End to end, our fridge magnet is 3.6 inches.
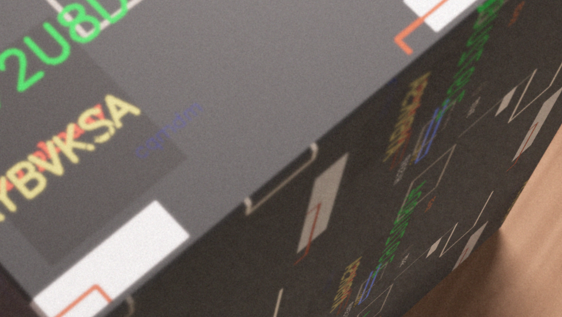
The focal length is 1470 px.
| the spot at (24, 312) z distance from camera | 8.4 inches. |
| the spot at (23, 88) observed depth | 8.6 inches. |
